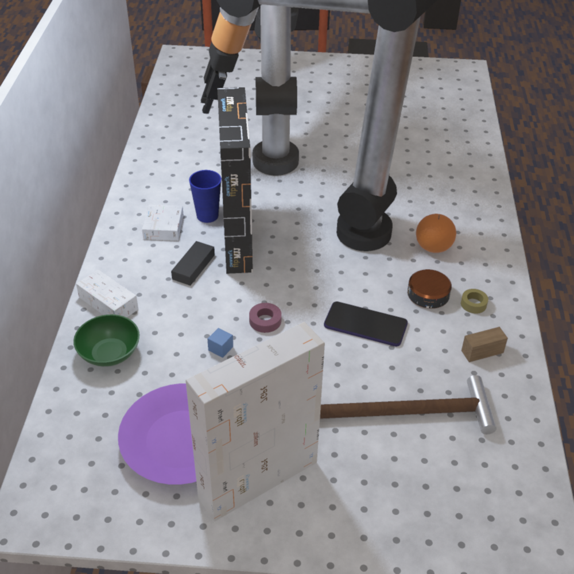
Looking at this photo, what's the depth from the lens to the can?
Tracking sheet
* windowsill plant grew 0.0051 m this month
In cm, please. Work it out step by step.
Real size ≈ 8.2 cm
Opposite edges: (408, 285), (450, 292)
Size in the image = √((450 − 408)² + (292 − 285)²) = 43 px
Focal length ≈ 840 px
Distance = focal length × real size ÷ size in the image = 840 × 8.2 ÷ 43 = 160.2 cm
